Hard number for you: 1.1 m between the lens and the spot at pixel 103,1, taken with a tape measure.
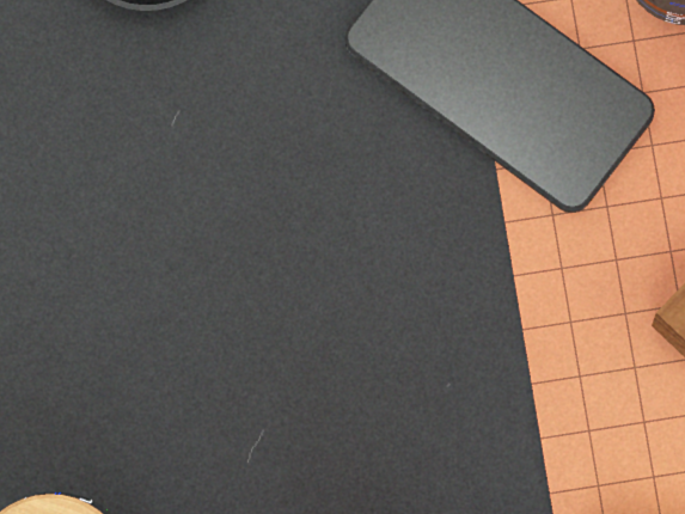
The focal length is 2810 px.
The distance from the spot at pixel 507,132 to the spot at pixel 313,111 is 0.08 m.
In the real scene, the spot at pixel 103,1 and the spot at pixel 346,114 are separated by 0.1 m, point to point.
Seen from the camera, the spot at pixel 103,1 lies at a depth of 1.1 m.
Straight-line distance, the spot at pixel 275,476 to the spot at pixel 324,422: 0.03 m.
